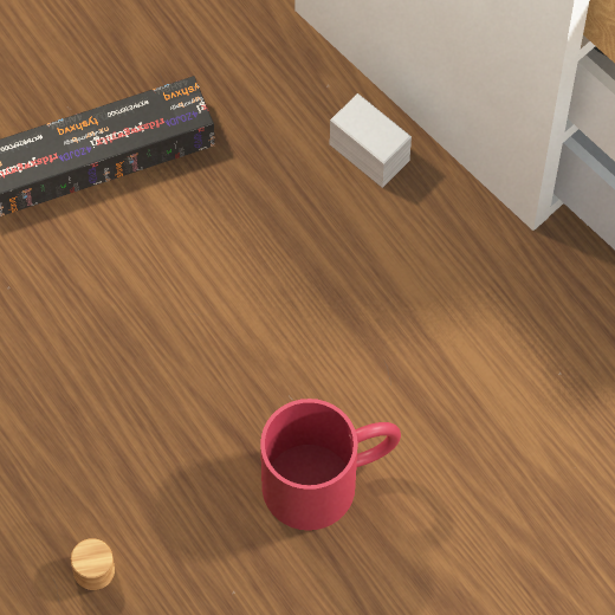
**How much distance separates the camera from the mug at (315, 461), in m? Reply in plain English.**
Maybe 2.2 m.

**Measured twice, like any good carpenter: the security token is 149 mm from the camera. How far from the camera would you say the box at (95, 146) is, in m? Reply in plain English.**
Depth: 2.26 m.

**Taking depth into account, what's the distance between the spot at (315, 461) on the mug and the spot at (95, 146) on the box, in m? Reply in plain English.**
They're about 0.3 m apart.

